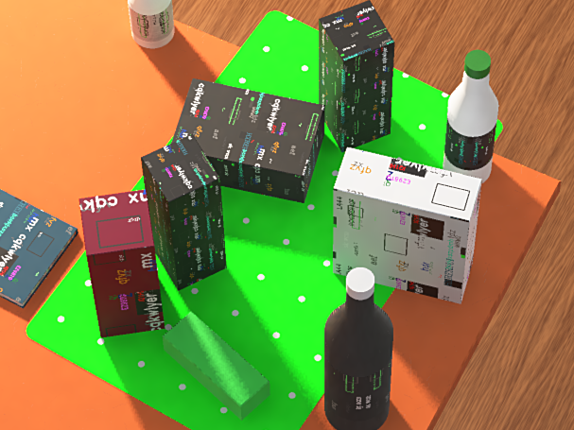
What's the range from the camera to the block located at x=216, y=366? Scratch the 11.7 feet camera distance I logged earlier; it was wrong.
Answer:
8.6 feet or so.
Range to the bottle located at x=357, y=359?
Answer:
About 8 feet from the camera.
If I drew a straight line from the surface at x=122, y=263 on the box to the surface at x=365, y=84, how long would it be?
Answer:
The distance is about 1.3 feet.
